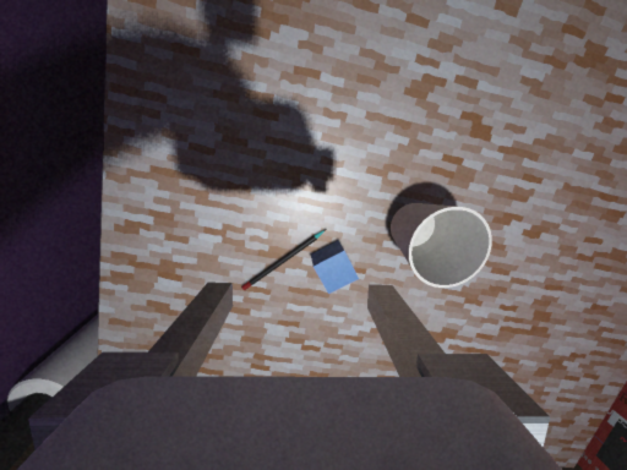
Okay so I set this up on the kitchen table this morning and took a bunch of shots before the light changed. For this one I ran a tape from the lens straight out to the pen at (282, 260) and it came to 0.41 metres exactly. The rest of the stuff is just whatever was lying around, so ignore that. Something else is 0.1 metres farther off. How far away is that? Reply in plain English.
It works out to 0.51 metres.

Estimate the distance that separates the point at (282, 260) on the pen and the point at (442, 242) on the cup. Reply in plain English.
Straight line: 0.221 metres.

